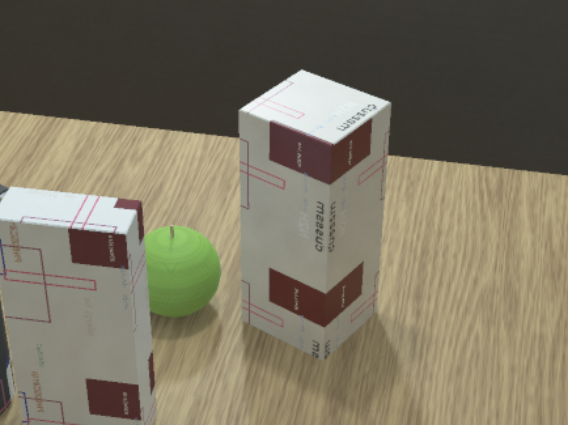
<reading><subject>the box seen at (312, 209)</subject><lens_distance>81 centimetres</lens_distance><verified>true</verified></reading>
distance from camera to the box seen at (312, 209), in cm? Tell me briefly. 81 centimetres, as you mentioned.
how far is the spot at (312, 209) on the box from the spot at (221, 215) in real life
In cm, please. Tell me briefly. I get 22.7 centimetres.
